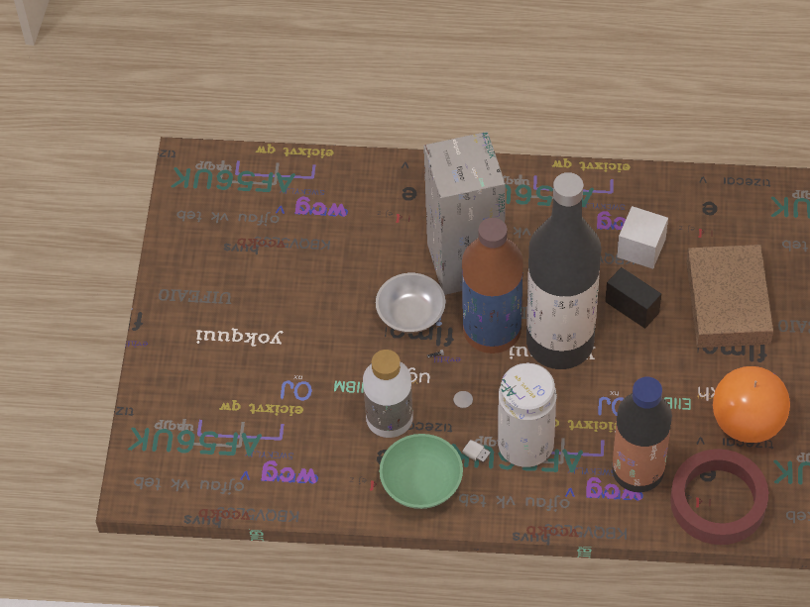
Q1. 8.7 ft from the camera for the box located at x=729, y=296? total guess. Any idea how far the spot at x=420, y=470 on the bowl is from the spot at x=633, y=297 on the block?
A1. 1 ft

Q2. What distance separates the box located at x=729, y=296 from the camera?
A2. 8.5 ft

